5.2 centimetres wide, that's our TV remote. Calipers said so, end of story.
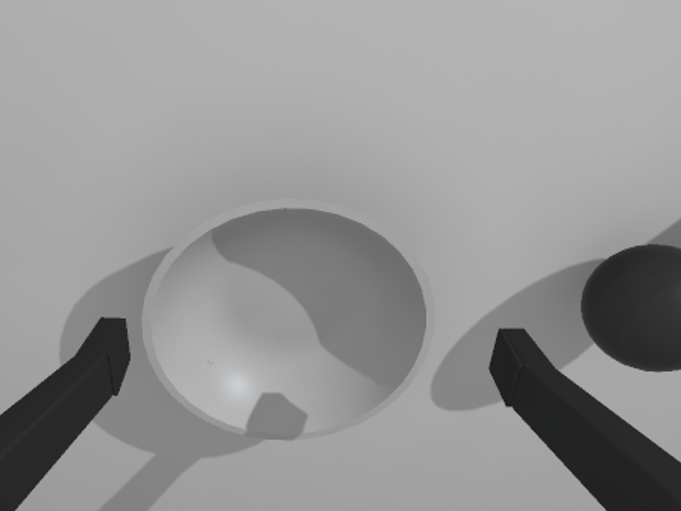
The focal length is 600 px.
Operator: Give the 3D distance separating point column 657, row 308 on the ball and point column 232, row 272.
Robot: The distance is about 13.6 centimetres.
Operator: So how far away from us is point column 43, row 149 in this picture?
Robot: Maybe 18.5 centimetres.
